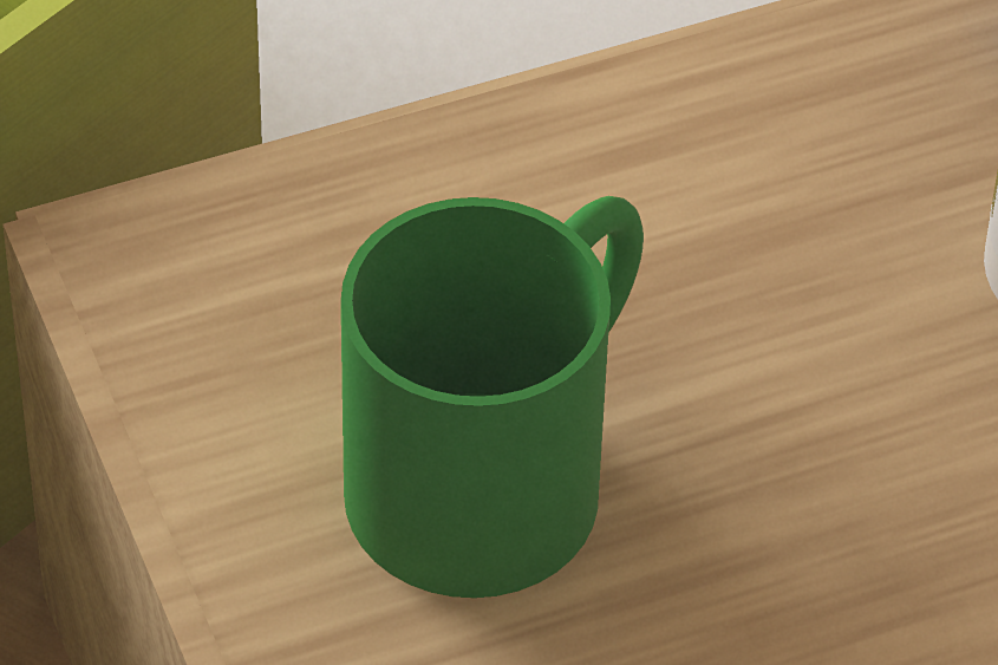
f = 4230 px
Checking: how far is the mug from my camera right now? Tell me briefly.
Maybe 116.5 centimetres.

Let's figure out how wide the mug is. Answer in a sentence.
My estimate is 6.9 centimetres.

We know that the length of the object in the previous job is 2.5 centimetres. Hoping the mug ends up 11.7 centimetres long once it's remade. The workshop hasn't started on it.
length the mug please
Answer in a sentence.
It comes to about 10.9 centimetres.

